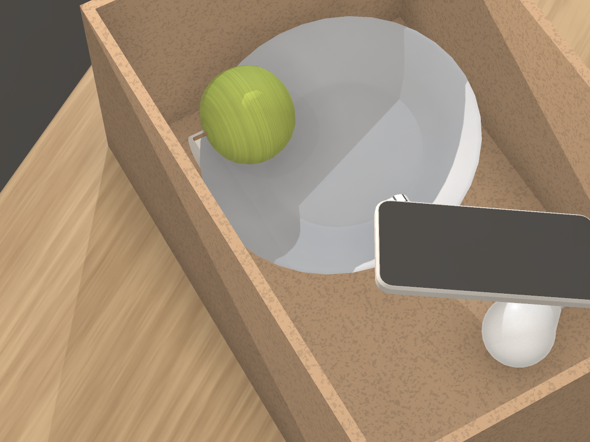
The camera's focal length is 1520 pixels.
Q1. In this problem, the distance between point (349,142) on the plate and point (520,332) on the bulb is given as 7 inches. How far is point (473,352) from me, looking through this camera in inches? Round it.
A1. 42

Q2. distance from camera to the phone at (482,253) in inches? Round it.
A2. 38

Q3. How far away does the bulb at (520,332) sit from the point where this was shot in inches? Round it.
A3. 40

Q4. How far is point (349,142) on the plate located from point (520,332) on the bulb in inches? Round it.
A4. 7

